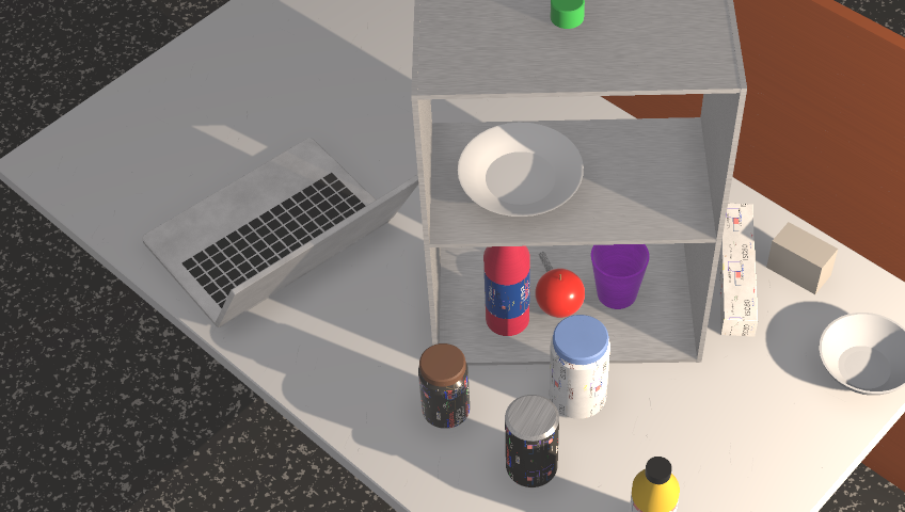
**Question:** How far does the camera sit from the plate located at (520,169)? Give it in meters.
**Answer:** 1.85

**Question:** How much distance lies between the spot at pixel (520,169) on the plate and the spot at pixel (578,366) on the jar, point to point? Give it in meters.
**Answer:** 0.26

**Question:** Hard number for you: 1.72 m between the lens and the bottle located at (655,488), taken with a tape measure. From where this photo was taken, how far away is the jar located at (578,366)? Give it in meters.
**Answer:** 1.84

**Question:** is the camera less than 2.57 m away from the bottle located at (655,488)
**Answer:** Yes

